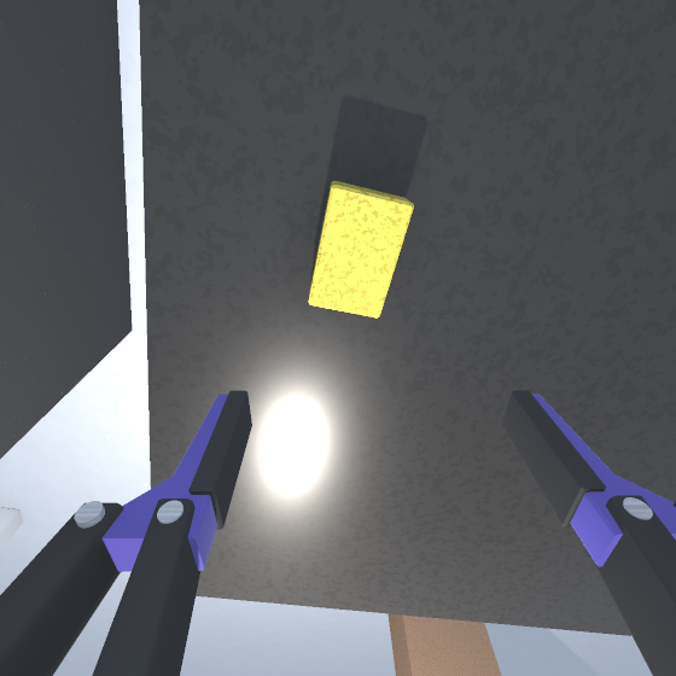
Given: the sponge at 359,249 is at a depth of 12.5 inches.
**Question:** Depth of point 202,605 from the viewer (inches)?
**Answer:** 95.2 inches

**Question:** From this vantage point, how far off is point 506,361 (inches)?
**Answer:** 17 inches

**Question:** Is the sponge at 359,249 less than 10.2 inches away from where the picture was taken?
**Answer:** No

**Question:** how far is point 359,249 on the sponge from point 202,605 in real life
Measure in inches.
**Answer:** 117.4 inches

